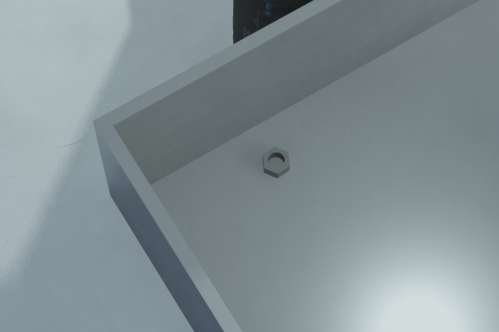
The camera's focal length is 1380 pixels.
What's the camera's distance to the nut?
866 mm.
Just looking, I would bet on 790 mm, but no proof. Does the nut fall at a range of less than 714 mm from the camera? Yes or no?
No.
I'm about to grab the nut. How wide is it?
16 mm.
